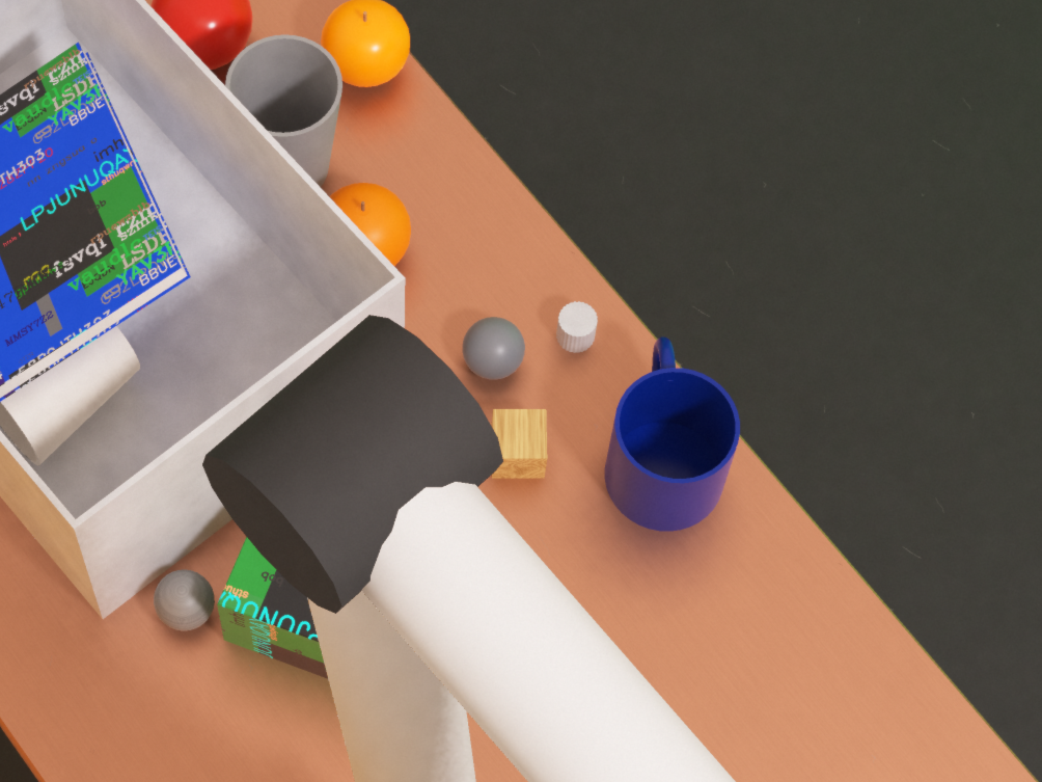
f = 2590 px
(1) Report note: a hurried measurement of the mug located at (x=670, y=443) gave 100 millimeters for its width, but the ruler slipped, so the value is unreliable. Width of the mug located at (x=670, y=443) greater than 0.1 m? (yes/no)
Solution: no
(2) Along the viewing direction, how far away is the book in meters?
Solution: ~1.72 m
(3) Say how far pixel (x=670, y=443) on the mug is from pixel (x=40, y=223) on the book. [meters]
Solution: ~0.45 m
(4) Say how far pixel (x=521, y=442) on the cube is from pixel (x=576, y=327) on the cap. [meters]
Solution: ~0.1 m
